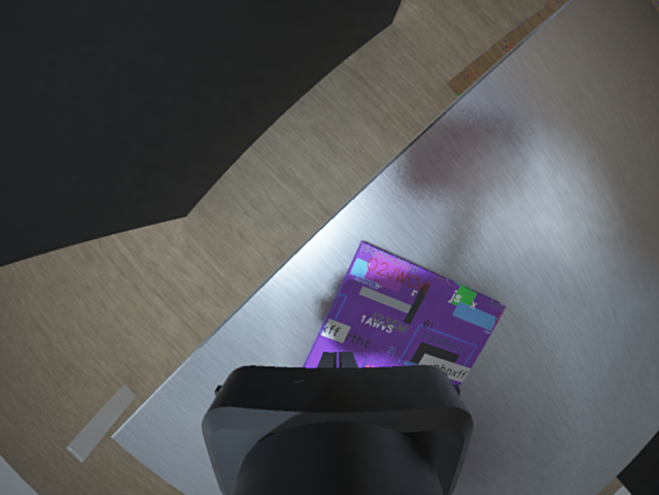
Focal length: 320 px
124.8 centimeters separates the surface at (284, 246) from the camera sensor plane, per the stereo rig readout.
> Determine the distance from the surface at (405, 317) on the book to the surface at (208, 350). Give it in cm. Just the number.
20.6
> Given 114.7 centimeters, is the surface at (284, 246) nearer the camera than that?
No.
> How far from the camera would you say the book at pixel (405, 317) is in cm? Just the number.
29
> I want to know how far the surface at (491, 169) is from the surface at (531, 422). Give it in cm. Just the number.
35.4
